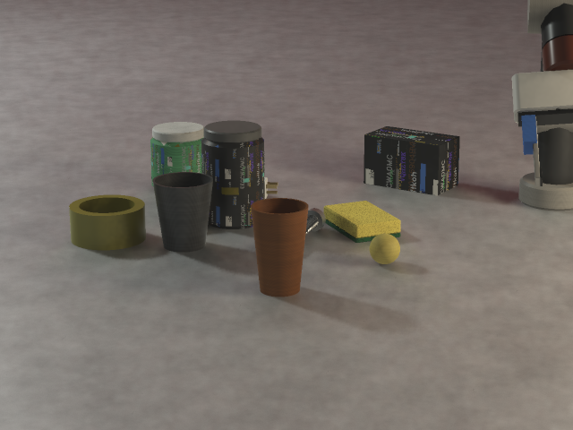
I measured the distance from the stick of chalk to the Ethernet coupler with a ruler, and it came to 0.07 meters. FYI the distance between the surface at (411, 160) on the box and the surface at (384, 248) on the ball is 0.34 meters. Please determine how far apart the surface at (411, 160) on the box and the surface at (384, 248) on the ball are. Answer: 0.34 meters
